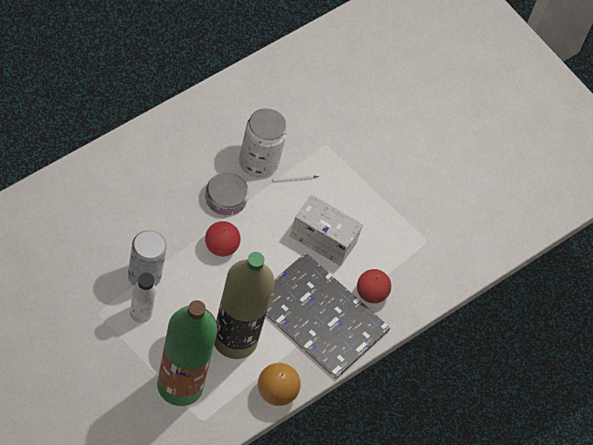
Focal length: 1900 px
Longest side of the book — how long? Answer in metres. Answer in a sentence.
I make the book about 0.23m.

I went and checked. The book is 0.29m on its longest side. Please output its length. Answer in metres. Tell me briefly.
0.29m.

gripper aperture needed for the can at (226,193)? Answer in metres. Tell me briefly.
0.1m wide.

